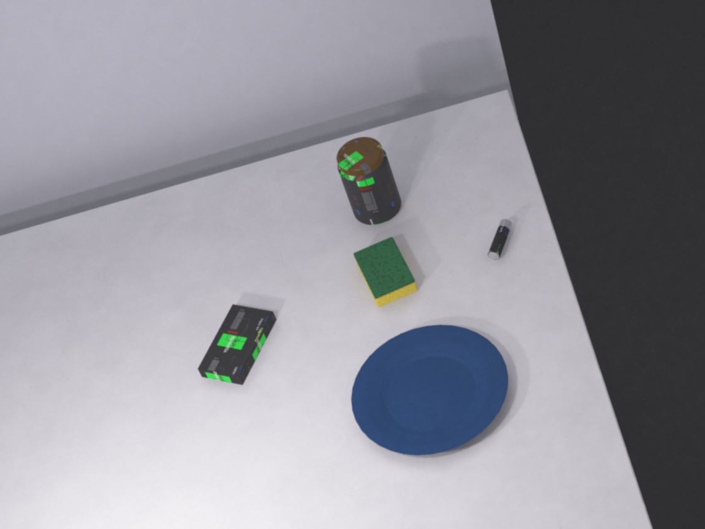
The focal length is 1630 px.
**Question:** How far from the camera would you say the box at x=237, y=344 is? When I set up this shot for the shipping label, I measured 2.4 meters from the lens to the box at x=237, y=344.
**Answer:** 2.4 meters.

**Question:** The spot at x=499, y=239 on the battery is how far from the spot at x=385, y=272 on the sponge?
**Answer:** Approx. 0.18 meters.

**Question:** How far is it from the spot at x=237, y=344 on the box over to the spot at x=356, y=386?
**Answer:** Approx. 0.21 meters.

